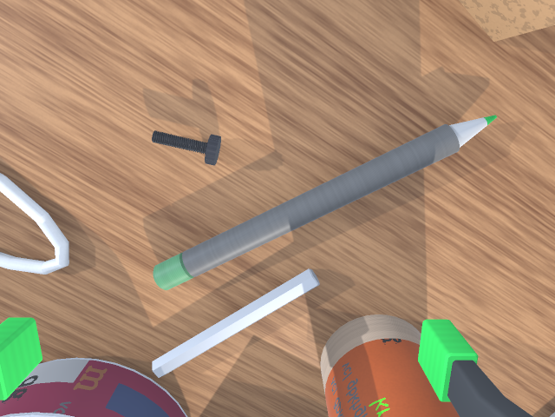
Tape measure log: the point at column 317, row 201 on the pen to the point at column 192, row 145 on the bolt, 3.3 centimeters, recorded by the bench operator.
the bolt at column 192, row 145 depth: 8.9 centimeters
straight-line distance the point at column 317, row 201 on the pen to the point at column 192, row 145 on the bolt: 3.3 centimeters
